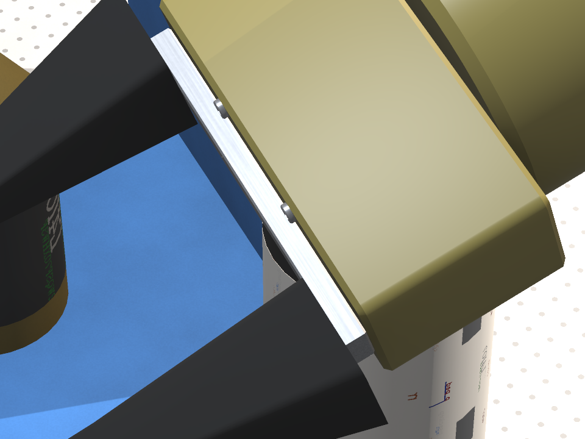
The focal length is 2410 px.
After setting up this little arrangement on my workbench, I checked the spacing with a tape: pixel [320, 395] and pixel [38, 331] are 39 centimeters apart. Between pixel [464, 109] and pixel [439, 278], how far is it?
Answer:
Around 4 centimeters
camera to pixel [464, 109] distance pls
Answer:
Around 52.9 centimeters
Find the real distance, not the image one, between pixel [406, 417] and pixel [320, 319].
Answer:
Around 23.7 centimeters
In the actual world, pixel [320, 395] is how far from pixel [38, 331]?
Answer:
39 centimeters
